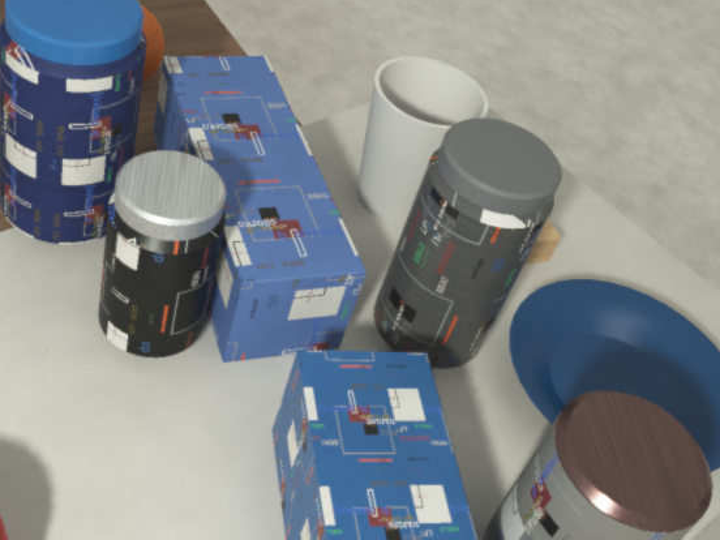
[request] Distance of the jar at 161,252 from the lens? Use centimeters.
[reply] about 49.4 cm
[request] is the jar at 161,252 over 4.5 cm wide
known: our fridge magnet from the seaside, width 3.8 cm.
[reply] yes
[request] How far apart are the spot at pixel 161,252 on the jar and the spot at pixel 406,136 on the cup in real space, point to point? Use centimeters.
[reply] about 20.1 cm
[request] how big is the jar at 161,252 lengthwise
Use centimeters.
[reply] about 11.7 cm
